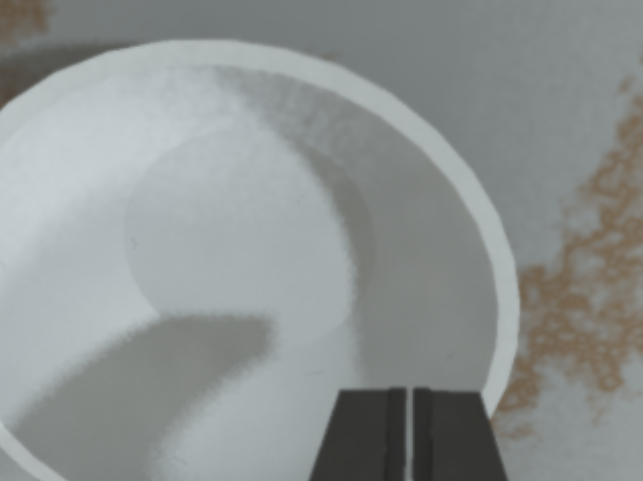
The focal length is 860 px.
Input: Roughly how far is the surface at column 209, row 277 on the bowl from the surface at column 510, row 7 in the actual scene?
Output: 67 millimetres
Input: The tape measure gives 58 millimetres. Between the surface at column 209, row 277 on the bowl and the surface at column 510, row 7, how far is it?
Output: 58 millimetres
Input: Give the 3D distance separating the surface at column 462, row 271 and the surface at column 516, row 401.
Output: 38 millimetres
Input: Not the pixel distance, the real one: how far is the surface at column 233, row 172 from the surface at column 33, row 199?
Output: 26 millimetres
